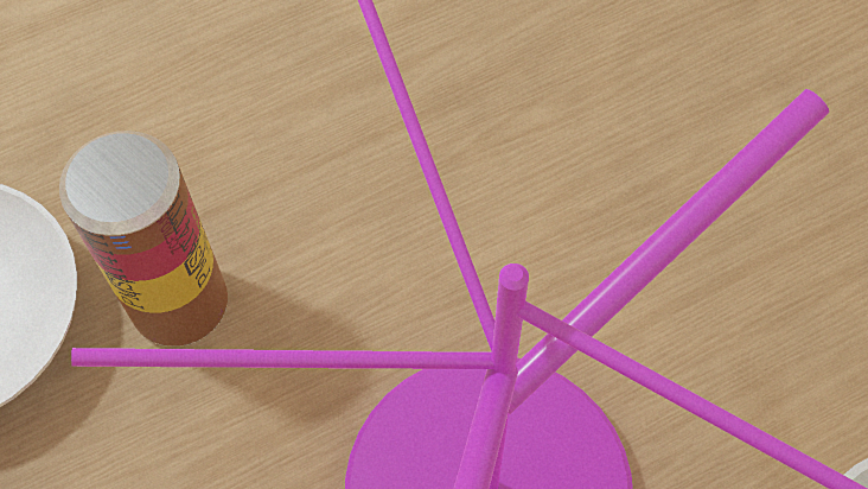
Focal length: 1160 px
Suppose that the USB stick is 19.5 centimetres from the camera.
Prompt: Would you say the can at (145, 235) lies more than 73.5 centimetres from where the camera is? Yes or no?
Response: No.

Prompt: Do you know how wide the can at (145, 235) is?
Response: 5.1 centimetres.

